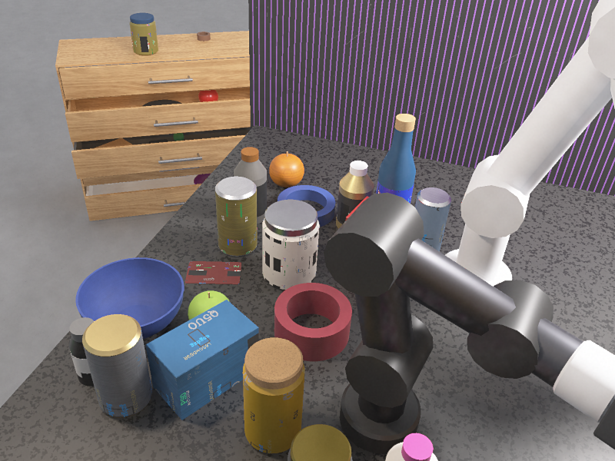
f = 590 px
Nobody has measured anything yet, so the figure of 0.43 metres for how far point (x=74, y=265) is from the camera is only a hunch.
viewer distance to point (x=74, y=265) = 2.031 metres
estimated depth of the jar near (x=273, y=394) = 0.639 metres
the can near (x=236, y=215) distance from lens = 0.944 metres
